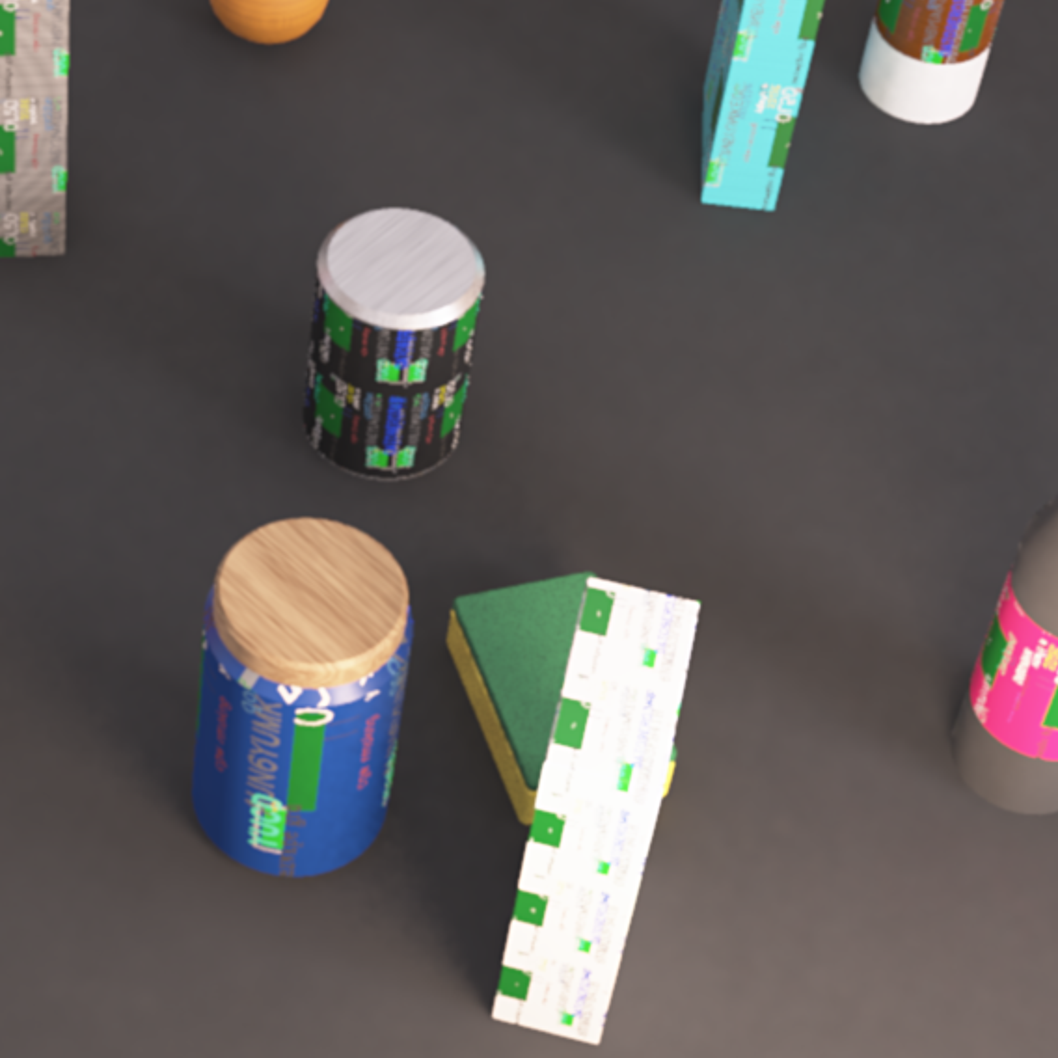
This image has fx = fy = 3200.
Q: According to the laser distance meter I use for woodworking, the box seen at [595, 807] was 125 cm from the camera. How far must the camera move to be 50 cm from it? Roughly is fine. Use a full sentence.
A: Going by the figure you gave, it's 75 cm.
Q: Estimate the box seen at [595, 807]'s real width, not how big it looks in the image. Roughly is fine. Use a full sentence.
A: The true width of the box seen at [595, 807] is 5 cm.
